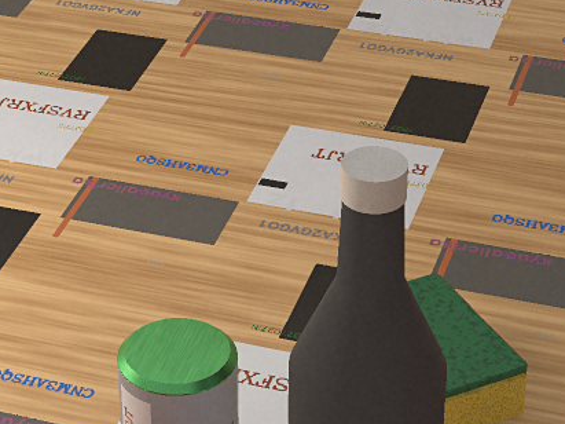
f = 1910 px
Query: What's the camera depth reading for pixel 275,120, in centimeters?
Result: 147.3 centimeters
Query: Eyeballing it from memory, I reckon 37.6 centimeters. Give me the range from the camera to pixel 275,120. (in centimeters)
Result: 147.3 centimeters
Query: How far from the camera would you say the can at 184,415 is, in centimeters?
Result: 102.4 centimeters
